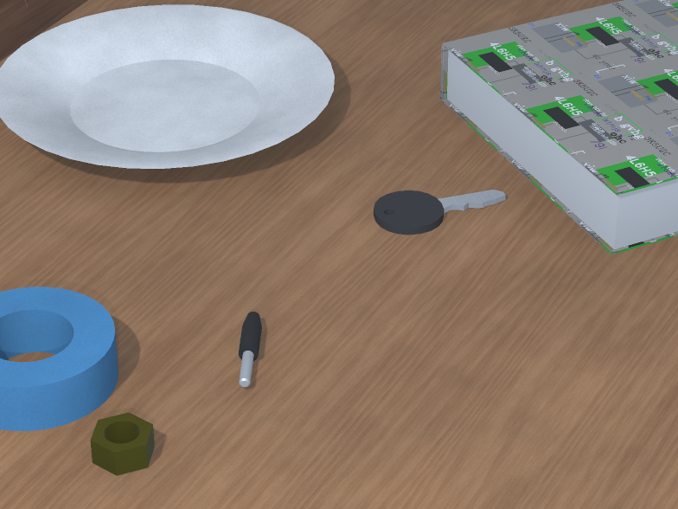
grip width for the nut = 0.8in
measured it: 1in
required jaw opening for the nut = 1in
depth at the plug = 34.9in
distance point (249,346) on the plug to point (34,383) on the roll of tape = 3.9in
